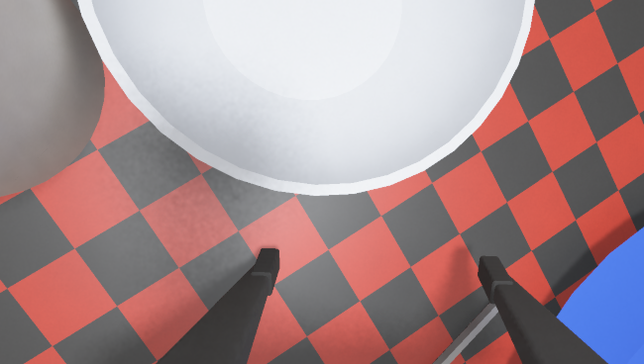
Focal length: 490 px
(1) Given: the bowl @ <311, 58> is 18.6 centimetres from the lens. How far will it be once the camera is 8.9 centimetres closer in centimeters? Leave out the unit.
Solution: 9.7
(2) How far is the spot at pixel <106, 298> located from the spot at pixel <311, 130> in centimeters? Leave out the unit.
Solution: 9.8
